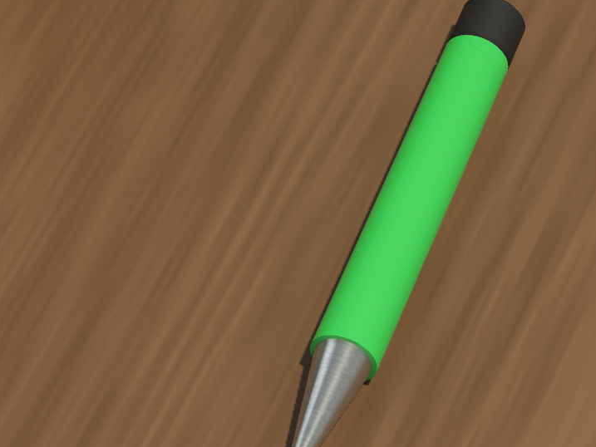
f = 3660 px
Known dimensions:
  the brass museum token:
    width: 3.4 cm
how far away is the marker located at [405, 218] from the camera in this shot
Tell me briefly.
The distance between the lens and the marker located at [405, 218] is 64.7 cm.

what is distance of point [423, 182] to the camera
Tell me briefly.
The distance between the lens and point [423, 182] is 65.3 cm.

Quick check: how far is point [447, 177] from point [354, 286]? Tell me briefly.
Between point [447, 177] and point [354, 286], the distance is 3.1 cm.

